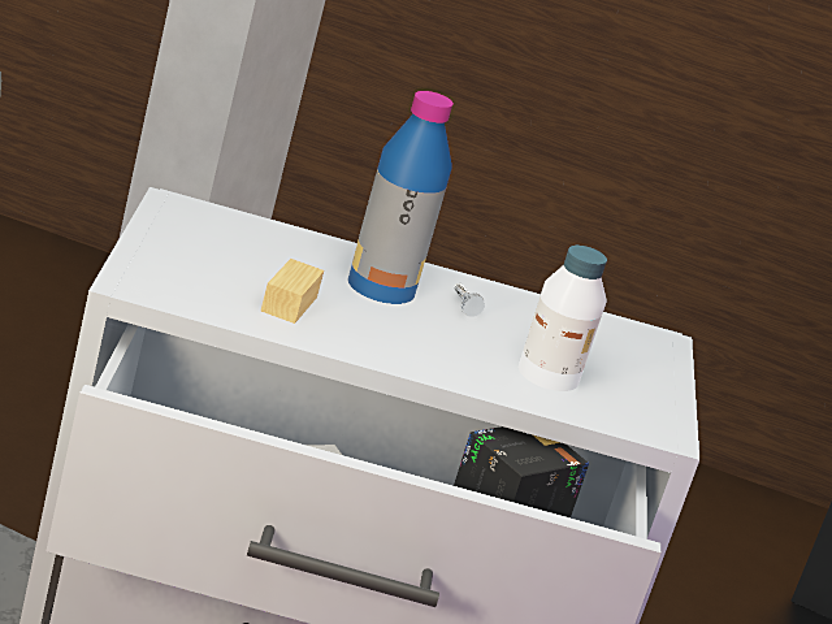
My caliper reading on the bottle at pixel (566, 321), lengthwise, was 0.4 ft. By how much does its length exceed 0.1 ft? That would be 0.3 ft.
